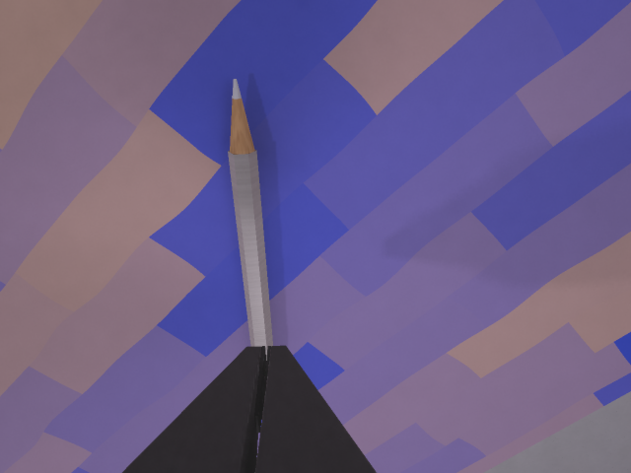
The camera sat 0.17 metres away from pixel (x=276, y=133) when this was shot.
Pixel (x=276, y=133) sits 0.17 metres from the camera.
